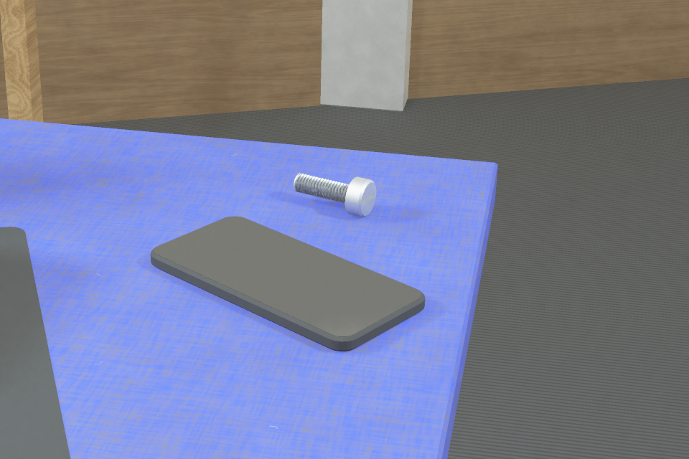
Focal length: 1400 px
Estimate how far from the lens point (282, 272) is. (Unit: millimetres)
748
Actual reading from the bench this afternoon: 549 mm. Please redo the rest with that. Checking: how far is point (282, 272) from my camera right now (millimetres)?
549
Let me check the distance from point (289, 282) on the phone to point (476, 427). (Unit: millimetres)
1119
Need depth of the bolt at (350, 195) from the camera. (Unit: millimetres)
604
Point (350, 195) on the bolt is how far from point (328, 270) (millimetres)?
61
